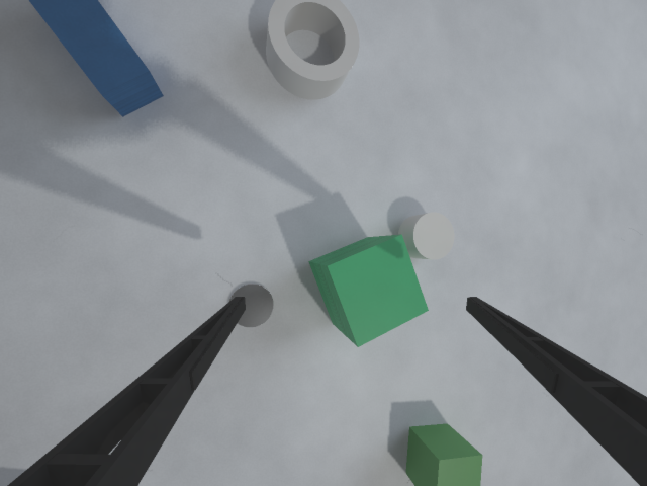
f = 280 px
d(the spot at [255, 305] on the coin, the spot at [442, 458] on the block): 0.13 meters
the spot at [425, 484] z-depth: 0.16 meters
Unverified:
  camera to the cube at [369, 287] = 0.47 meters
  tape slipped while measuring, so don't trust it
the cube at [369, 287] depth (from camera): 0.13 meters
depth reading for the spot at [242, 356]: 0.15 meters
